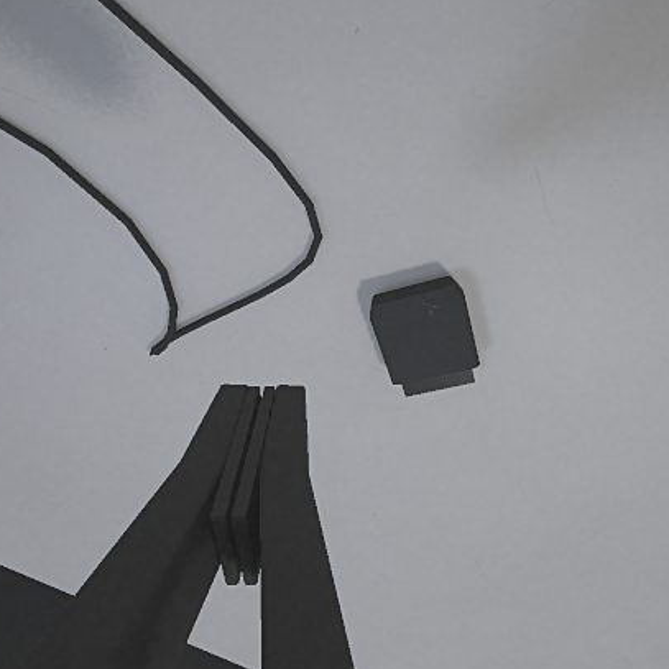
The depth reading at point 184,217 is 16.4 cm.
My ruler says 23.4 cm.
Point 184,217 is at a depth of 23.4 cm.
